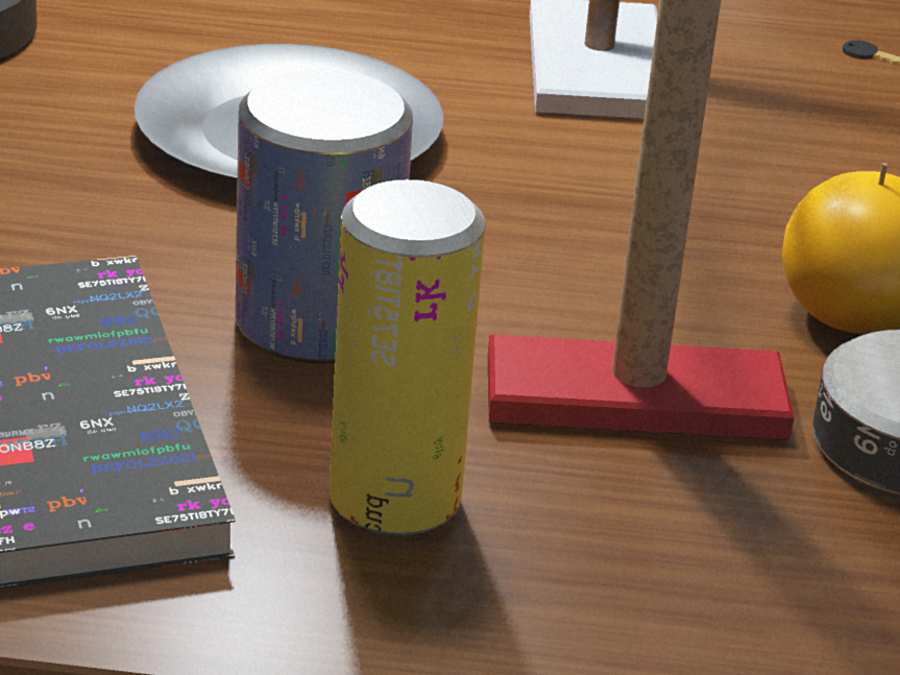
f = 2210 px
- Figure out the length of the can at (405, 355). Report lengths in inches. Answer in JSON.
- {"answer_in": 5.5}
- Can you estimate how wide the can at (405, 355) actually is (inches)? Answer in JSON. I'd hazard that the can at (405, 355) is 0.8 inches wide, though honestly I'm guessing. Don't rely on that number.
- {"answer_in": 2}
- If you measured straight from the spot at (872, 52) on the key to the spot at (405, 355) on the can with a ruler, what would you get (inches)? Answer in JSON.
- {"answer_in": 21.9}
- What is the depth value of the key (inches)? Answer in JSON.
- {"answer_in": 49.9}
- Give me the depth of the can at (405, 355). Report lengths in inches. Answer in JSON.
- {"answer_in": 32.1}
